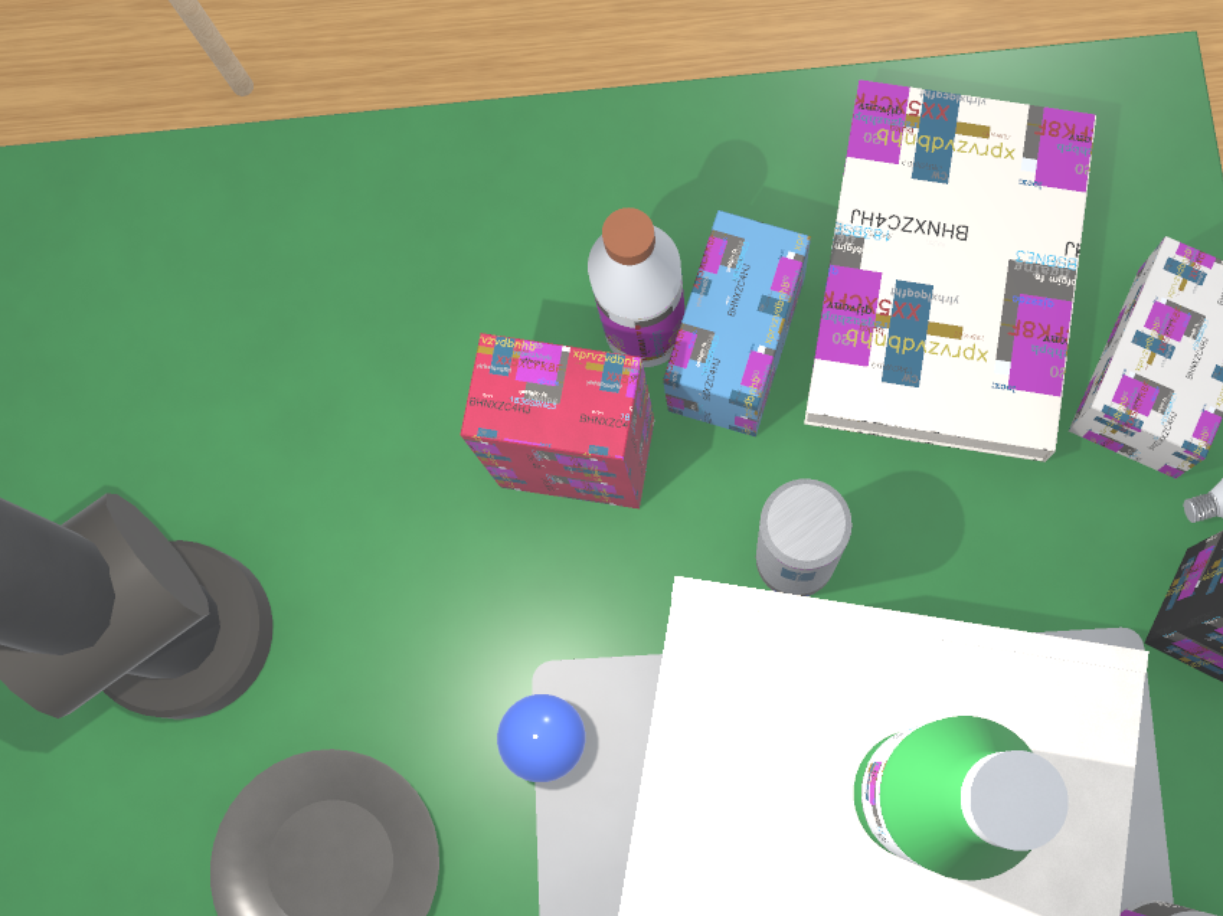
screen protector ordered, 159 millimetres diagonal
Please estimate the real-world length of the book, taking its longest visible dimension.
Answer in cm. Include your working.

Depth: about 93.6 cm
Edges: (928, 442), (981, 98)
Size in pixels = sqrt((981 - 928)^2 + (442 - 98)^2) = 348 px
Focal length: about 1380 px
True size = depth * size in pixels / focal length = 93.6 * 348 / 1380 = 23.6 cm
